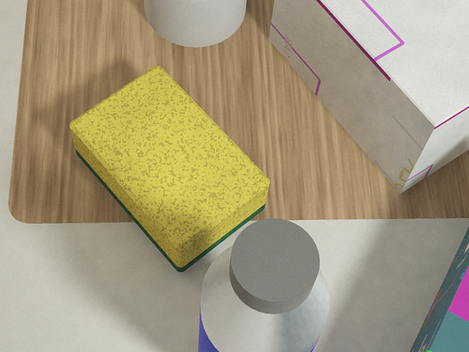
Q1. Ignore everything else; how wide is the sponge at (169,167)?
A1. 0.063 meters

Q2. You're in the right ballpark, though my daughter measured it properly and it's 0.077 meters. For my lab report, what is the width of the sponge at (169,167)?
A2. 0.077 meters

